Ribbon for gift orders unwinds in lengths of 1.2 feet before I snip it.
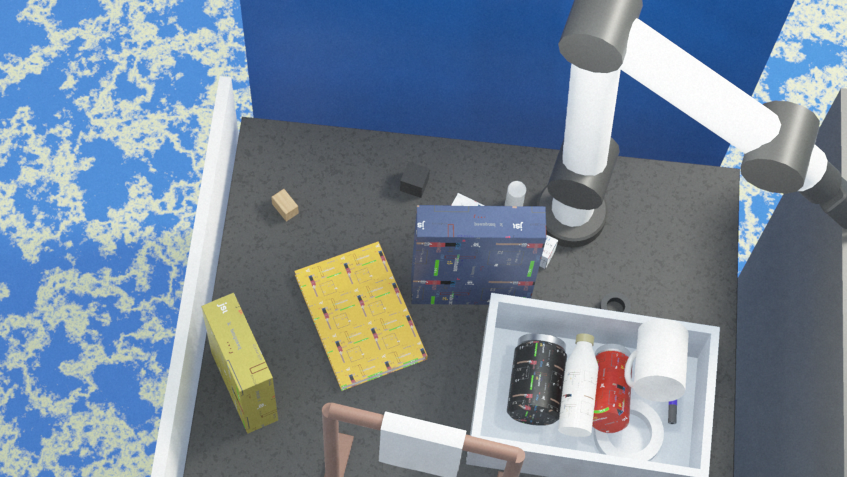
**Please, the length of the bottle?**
The true length of the bottle, not its pixel size, is 0.6 feet.

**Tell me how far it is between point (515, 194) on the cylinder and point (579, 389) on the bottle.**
The distance from point (515, 194) on the cylinder to point (579, 389) on the bottle is 1.3 feet.

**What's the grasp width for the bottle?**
Width-wise, the bottle comes in at 0.2 feet.

